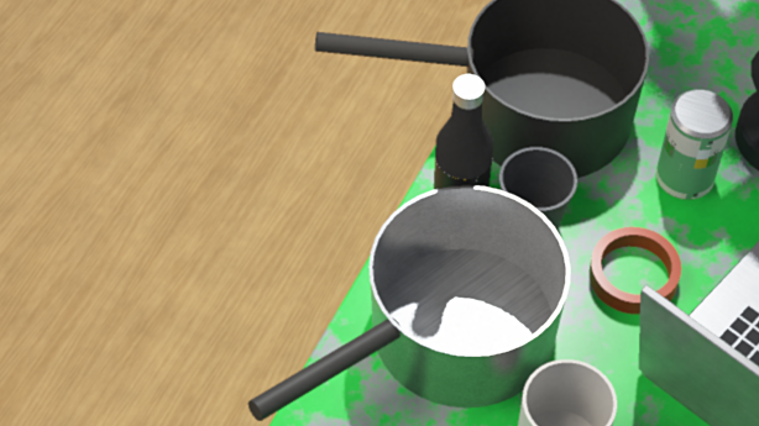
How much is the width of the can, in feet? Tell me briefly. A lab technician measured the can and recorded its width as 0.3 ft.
In reality, the can is 0.3 ft wide.
